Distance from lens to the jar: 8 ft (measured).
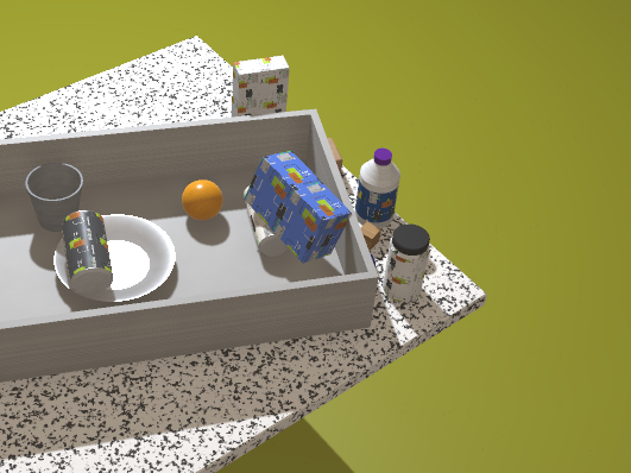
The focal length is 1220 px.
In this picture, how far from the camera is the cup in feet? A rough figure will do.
8 ft
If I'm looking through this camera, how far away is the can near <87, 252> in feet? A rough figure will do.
8 ft
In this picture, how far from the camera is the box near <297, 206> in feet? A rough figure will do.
8 ft
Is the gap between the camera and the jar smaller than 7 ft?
no
